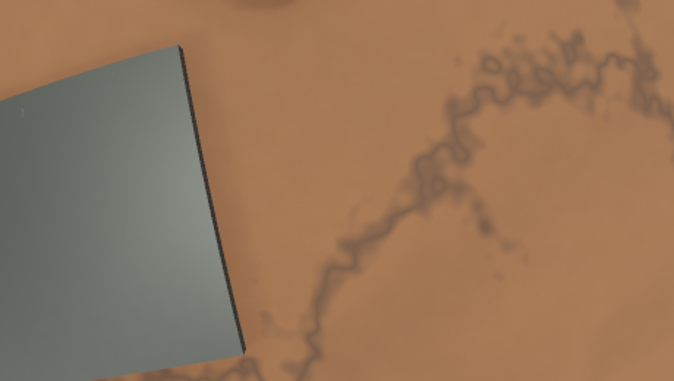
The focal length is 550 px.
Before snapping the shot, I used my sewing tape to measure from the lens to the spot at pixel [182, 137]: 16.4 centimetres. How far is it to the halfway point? 8.2 centimetres
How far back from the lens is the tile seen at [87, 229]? ~16.3 centimetres
